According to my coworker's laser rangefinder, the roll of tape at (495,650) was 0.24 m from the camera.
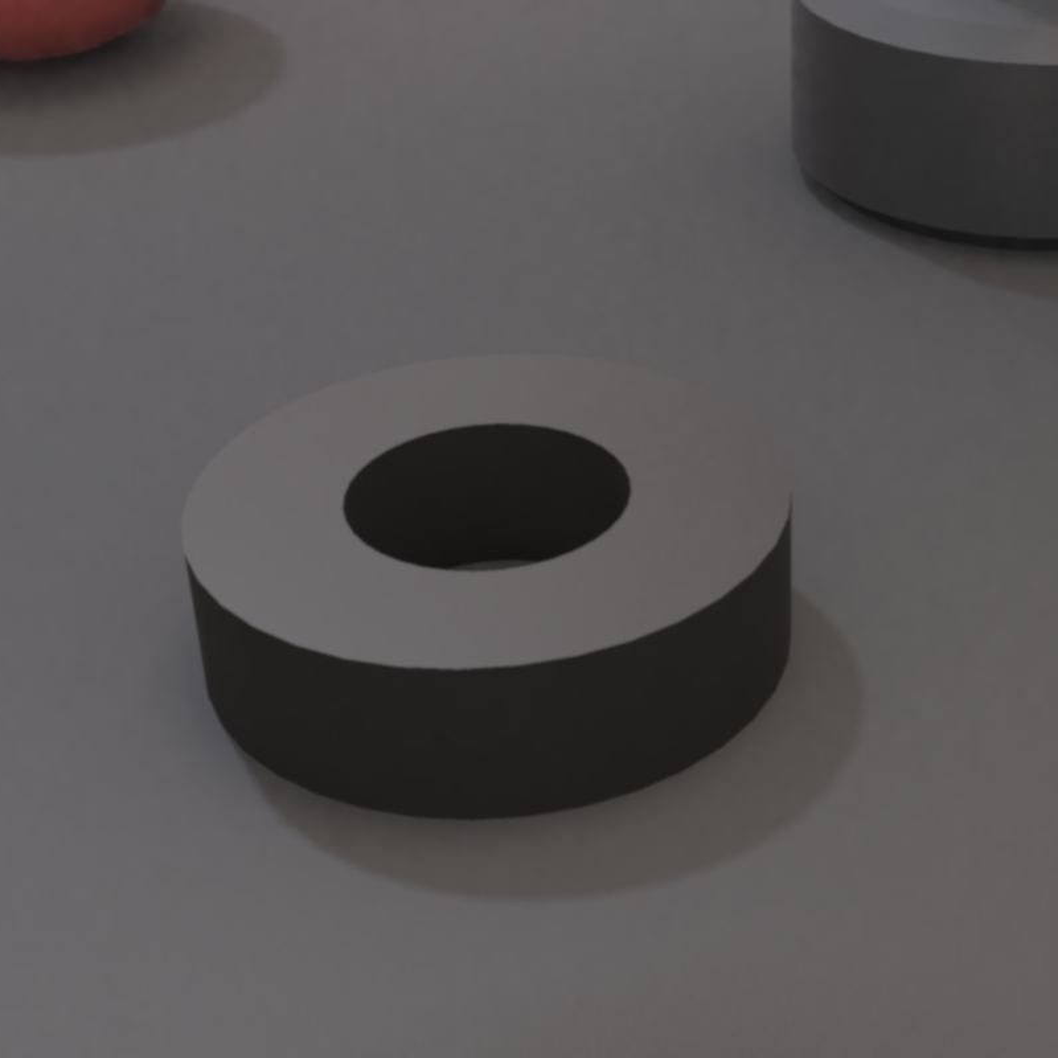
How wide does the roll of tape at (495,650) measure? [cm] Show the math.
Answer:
Distance from the camera = 24.0 cm (given)
Edges: (194, 604), (792, 569)
Size in the image = √((792 - 194)² + (604 - 569)²) = 599 px
Focal length ≈ 2290 px
Physical size = distance from the camera · size in the image / focal length = 24.0 · 599 / 2290 = 6.3 cm
